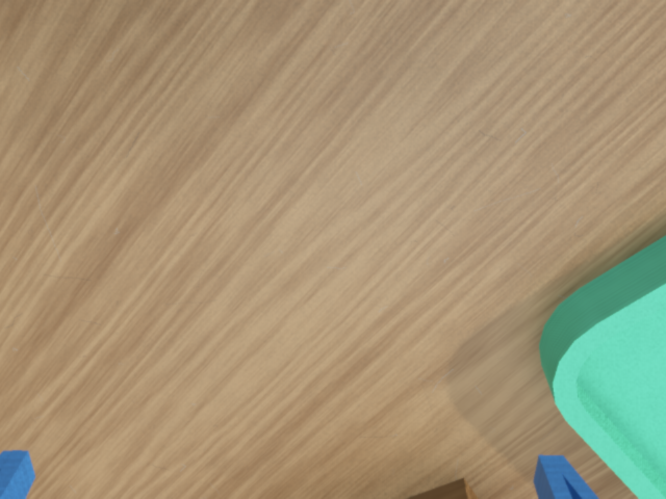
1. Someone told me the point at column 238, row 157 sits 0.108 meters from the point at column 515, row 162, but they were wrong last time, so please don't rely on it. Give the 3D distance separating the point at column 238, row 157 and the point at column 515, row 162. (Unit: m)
Around 0.084 meters
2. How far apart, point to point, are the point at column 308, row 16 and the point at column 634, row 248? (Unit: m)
Around 0.126 meters
